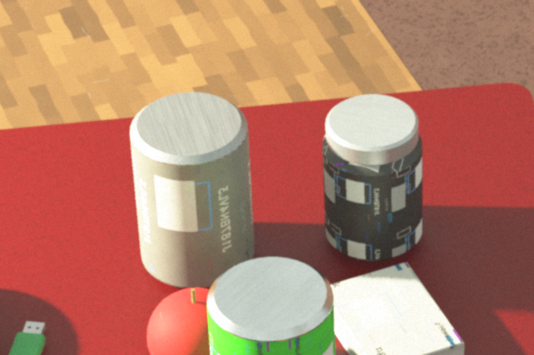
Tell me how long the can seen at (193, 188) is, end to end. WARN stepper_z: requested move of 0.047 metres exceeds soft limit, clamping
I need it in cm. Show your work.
Distance ≈ 171.3 cm
Opposite edges: (187, 92), (197, 288)
Span in pixels = √((197 - 187)² + (288 - 92)²) = 196 px
Focal length ≈ 2680 px
Actual span = distance × span in pixels / focal length = 171.3 × 196 / 2680 = 12.5 cm
